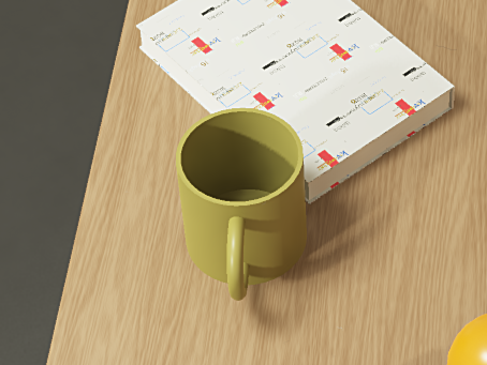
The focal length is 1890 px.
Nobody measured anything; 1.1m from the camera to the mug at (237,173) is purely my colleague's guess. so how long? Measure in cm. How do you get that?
Depth ≈ 117.1 cm
Endpoints: (237, 108), (246, 294)
Size in pixels = √((246 - 237)² + (294 - 108)²) = 186 px
True size = depth × size in pixels / focal length = 117.1 × 186 / 1890 = 11.5 cm
